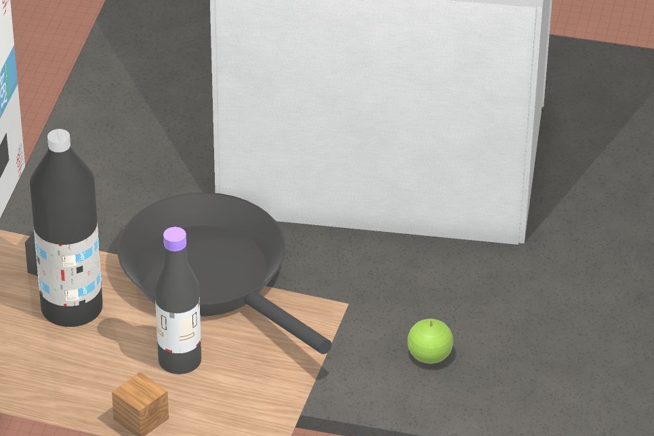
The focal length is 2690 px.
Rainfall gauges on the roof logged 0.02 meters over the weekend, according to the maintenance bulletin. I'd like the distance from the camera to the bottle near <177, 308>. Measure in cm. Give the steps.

Physical span ~ 6.0 cm
Edge pixels: (155, 301), (199, 299)
Span in pixels = sqrt((199 - 155)**2 + (301 - 299)**2) = 44 px
Distance = focal length * physical span / span in pixels = 2690 * 6.0 / 44 = 366.8 cm
